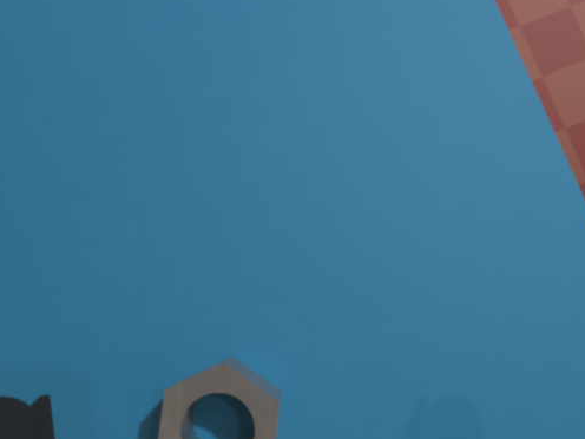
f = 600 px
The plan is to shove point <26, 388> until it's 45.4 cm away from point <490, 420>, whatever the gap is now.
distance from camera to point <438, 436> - 18.1 cm
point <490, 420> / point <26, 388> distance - 14.2 cm
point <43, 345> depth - 18.8 cm
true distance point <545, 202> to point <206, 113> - 11.1 cm
